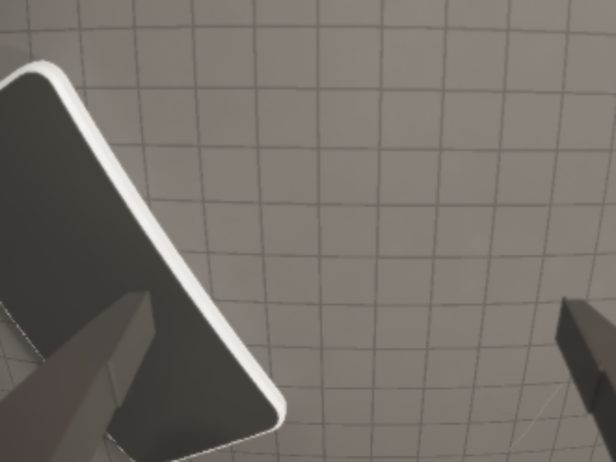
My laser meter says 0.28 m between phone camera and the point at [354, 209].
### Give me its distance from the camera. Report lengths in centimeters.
28 cm

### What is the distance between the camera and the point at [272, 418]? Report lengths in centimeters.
32.3 cm

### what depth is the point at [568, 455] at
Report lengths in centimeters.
34 cm

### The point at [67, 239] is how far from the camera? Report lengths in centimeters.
28.7 cm

